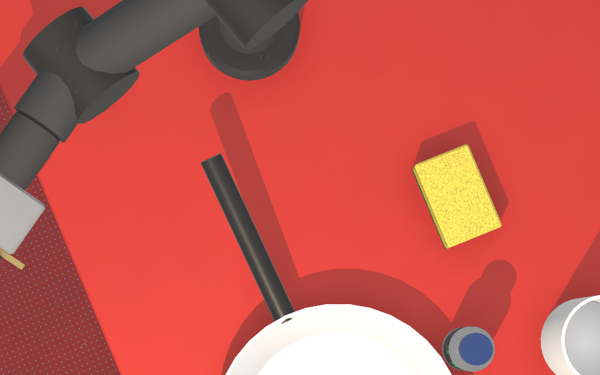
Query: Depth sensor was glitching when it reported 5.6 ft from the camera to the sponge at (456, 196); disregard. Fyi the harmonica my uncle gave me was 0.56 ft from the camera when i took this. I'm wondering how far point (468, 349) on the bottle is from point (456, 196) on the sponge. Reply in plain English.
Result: Just about 0.5 ft.
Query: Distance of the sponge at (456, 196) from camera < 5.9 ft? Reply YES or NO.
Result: YES
